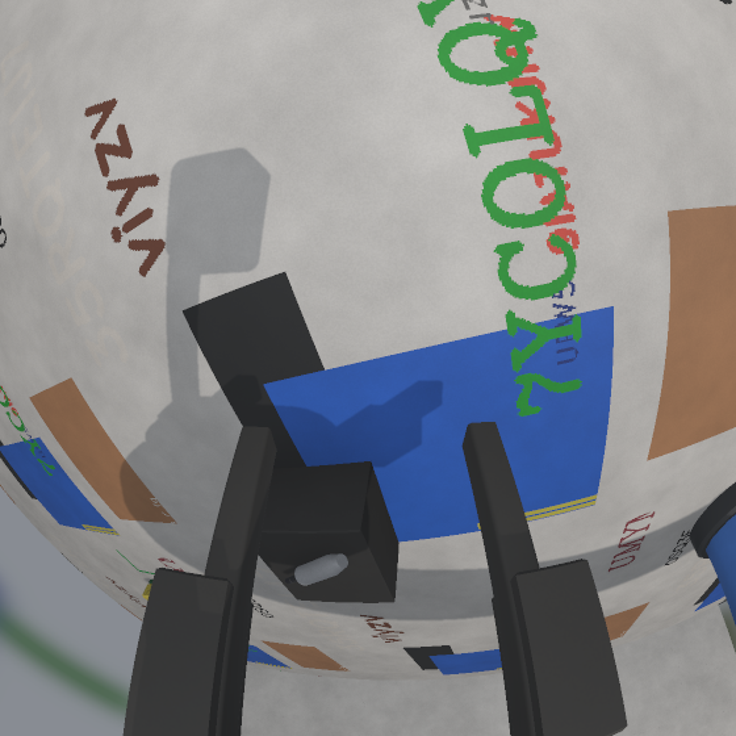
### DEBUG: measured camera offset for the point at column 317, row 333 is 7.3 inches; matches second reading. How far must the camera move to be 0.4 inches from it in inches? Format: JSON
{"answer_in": 6.9}

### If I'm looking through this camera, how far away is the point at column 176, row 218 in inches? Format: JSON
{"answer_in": 6.3}

